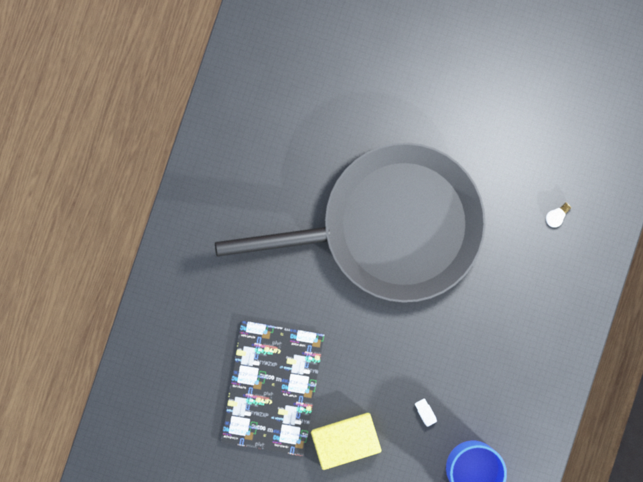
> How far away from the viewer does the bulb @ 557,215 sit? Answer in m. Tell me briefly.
Depth: 2.45 metres.
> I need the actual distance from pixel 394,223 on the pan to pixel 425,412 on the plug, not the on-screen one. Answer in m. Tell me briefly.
roughly 0.29 metres
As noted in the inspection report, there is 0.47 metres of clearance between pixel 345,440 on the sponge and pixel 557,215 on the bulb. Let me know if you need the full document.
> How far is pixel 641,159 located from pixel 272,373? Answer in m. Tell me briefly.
Straight line: 0.66 metres.
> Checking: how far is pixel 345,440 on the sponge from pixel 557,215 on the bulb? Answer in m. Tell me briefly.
0.47 metres
